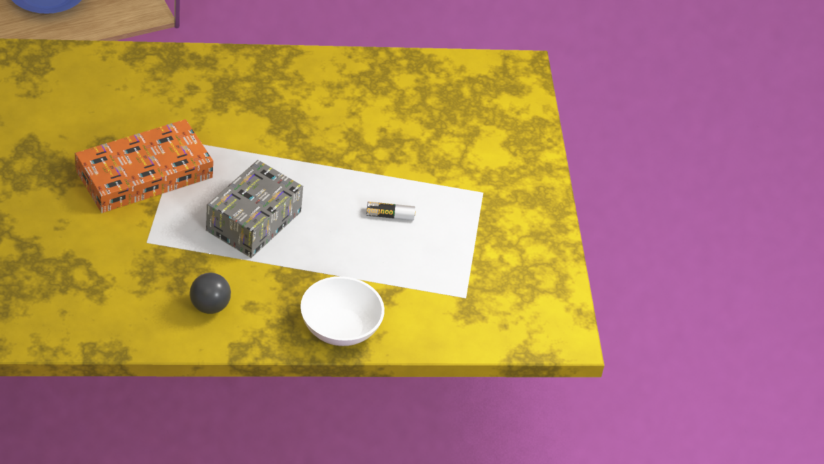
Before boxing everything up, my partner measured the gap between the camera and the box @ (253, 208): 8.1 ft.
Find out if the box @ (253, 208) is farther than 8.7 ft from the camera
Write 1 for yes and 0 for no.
0

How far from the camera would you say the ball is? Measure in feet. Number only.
7.8

